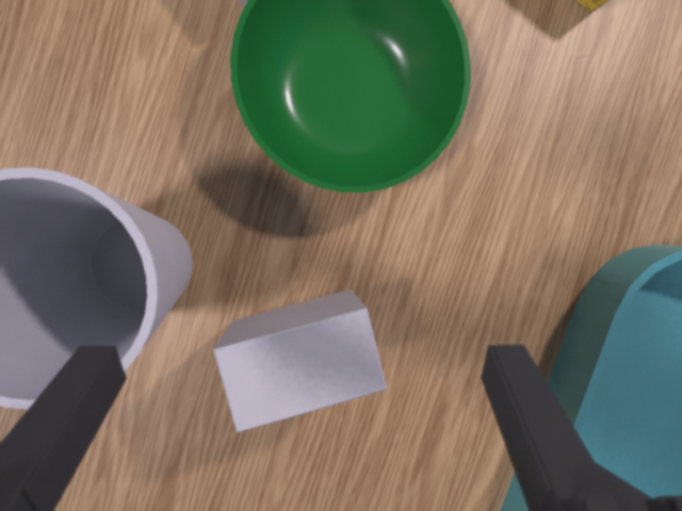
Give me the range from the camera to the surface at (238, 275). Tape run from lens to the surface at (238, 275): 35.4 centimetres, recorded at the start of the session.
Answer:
35.4 centimetres.
